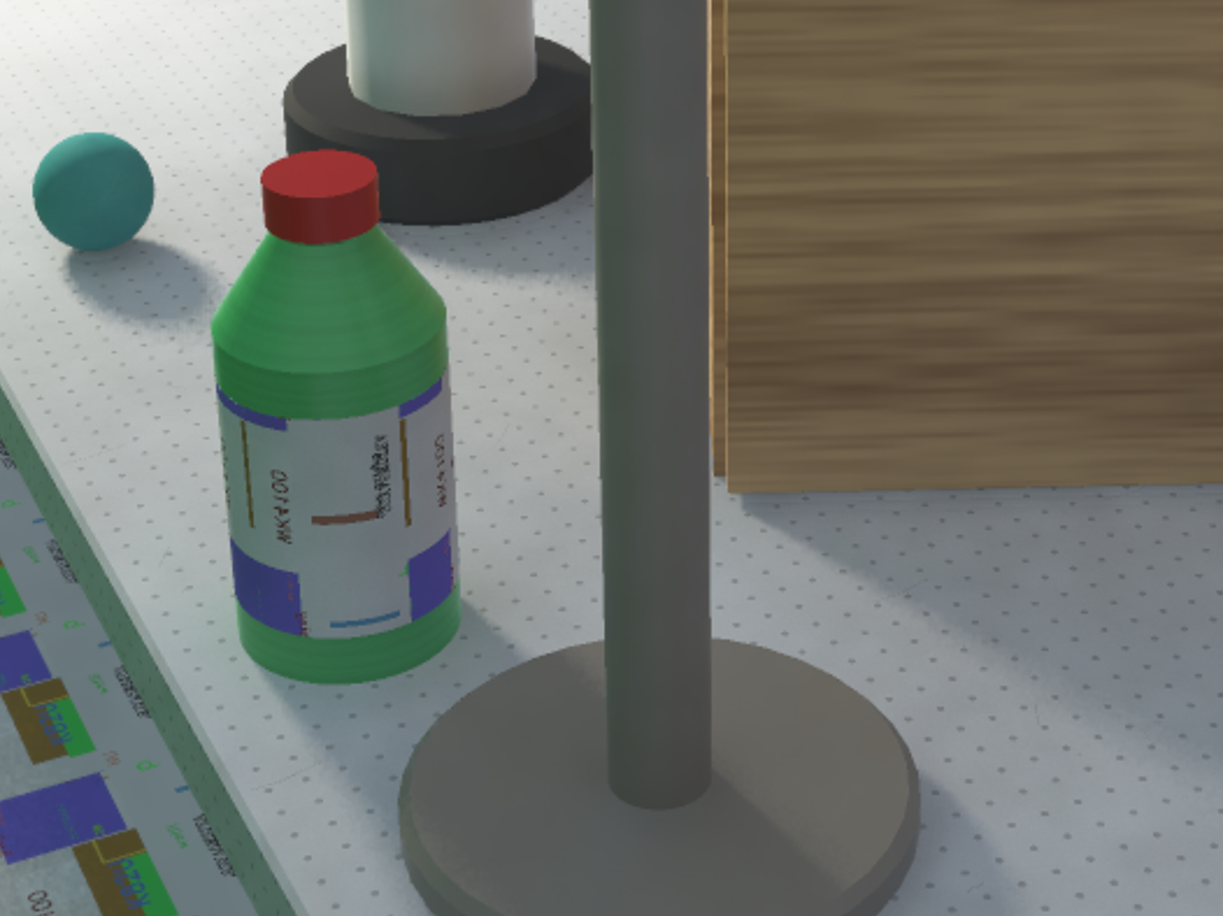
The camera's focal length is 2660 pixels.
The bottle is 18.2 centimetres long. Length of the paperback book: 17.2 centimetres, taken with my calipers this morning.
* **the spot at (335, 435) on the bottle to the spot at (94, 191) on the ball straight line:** 35.7 centimetres
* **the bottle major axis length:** 18.2 centimetres
